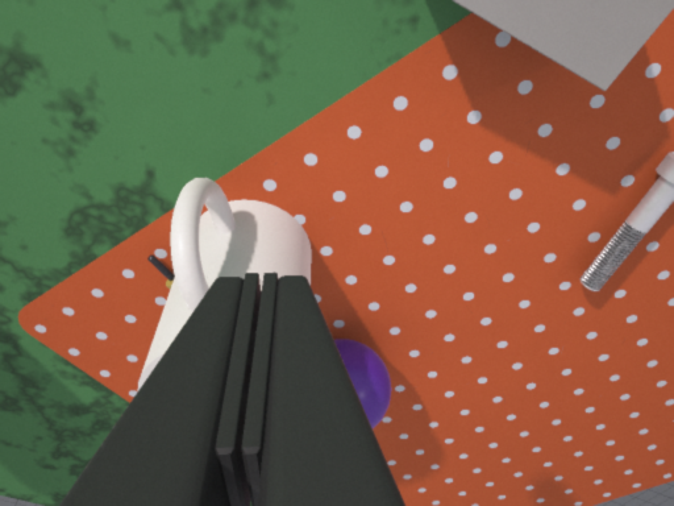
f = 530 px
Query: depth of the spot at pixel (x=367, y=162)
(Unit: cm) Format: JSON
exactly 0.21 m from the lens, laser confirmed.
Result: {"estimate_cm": 21}
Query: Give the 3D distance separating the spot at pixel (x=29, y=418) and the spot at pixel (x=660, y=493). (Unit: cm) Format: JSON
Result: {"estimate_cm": 178.5}
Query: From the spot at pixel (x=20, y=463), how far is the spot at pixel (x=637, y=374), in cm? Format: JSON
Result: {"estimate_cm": 36.7}
